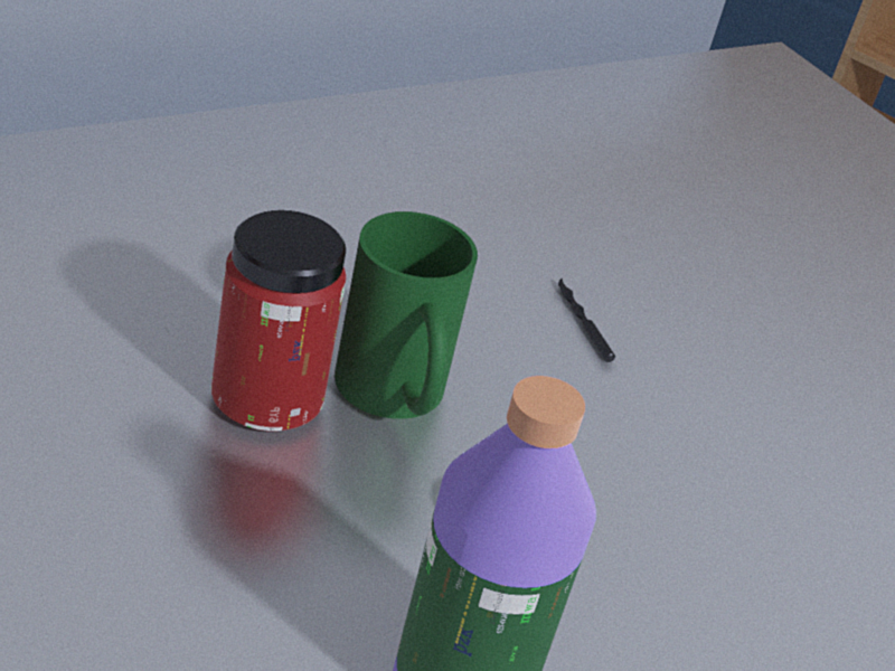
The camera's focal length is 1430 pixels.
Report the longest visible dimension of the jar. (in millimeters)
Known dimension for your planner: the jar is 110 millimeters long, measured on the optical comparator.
110 millimeters

